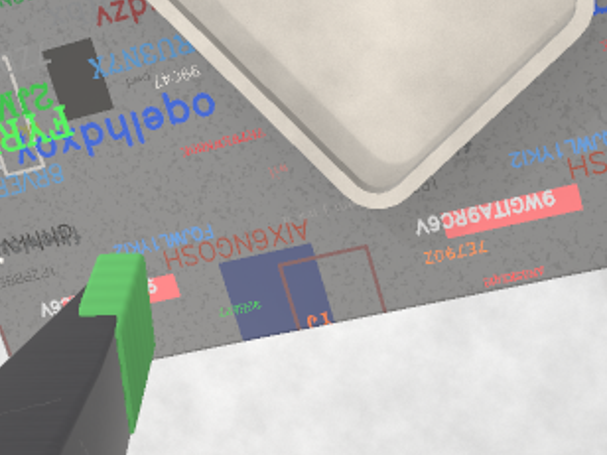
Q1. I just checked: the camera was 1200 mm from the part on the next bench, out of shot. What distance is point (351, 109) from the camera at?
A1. 405 mm.

